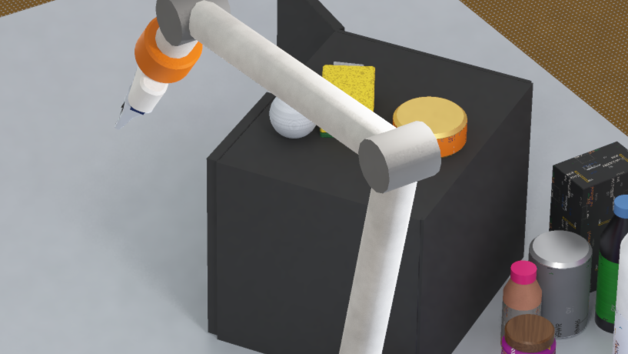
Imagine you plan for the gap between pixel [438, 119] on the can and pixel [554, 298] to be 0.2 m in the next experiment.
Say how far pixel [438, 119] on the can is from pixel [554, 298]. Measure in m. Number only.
0.27
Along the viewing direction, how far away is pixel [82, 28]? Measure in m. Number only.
4.78
